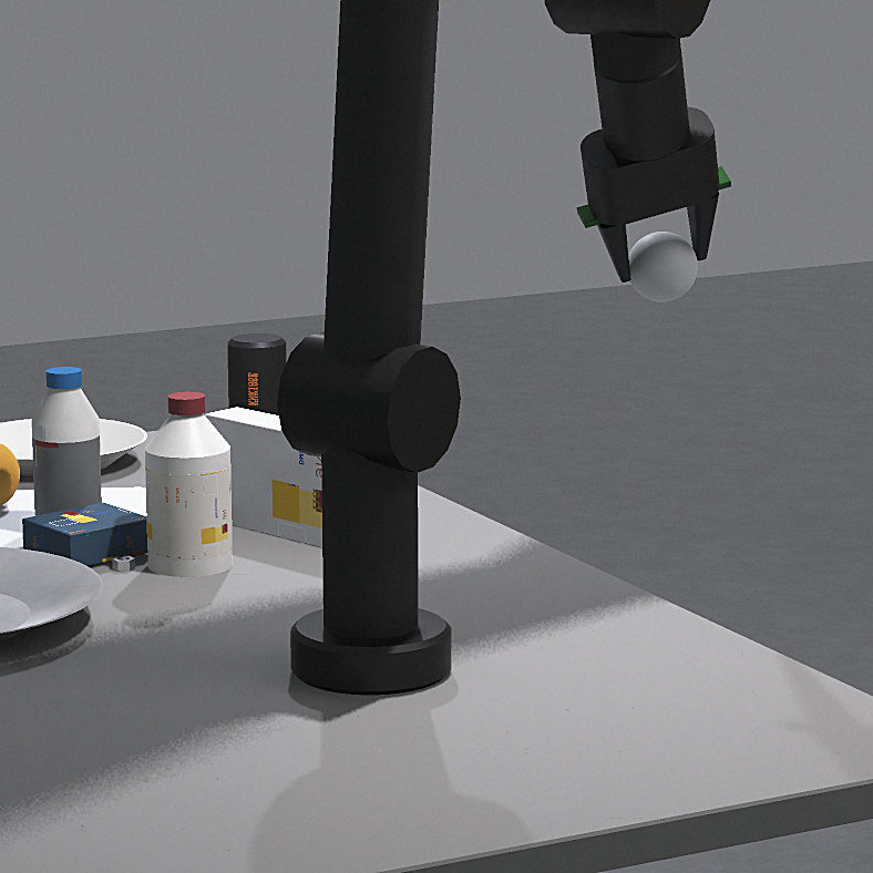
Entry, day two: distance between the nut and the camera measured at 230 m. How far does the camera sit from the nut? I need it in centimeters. Roughly 228 centimetres. The 230 m figure must have the wrong number or unit.
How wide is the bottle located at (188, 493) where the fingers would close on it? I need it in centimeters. 7 centimetres
